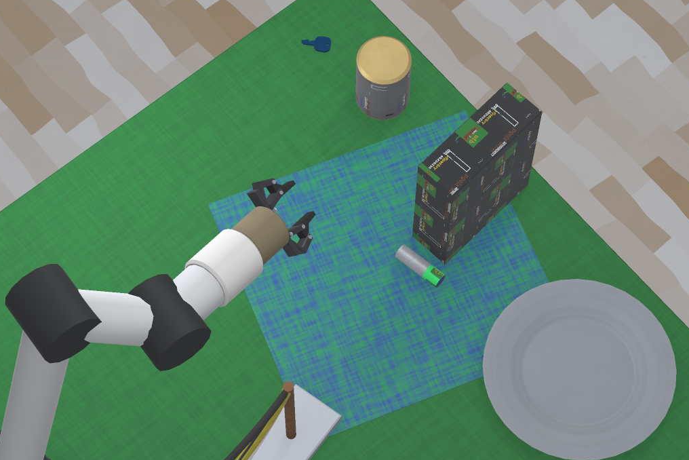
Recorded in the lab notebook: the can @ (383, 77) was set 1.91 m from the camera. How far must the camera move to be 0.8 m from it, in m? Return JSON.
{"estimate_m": 1.11}

